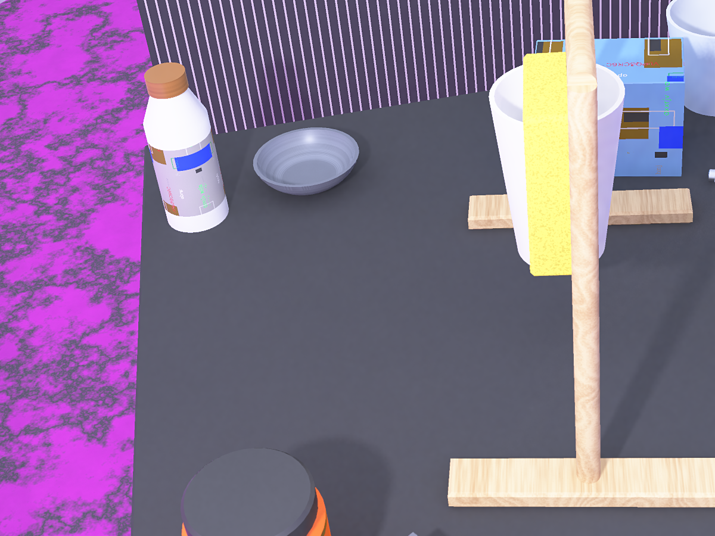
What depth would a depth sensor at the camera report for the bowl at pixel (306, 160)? 106.2 cm
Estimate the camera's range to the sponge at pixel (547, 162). 65.4 cm
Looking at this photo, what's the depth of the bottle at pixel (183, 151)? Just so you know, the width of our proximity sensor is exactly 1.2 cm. 96.4 cm
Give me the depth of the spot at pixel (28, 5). 339.4 cm
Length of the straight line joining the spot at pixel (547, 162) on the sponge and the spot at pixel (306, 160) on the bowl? 43.1 cm
